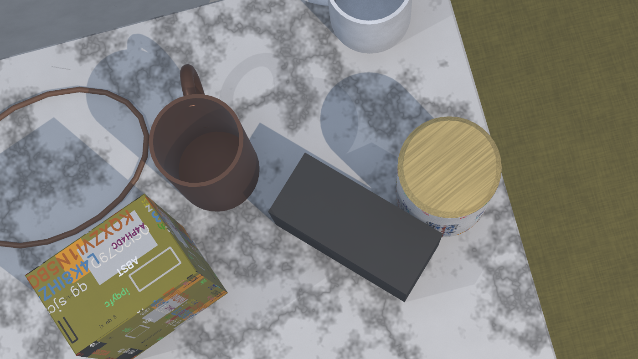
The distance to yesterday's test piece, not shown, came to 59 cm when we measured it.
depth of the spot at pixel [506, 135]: 191.1 cm
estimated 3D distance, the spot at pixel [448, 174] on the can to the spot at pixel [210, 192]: 17.5 cm
